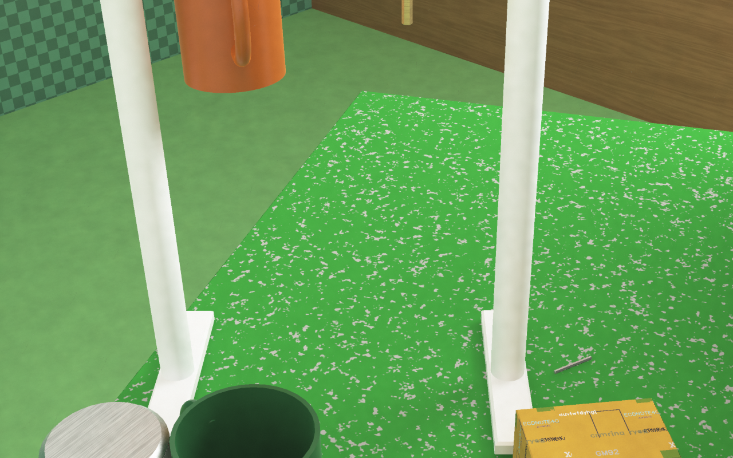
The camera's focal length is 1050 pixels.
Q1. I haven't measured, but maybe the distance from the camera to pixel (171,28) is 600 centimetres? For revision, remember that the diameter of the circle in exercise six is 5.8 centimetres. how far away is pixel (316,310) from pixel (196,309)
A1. 10.3 centimetres

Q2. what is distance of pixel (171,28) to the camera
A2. 366.3 centimetres

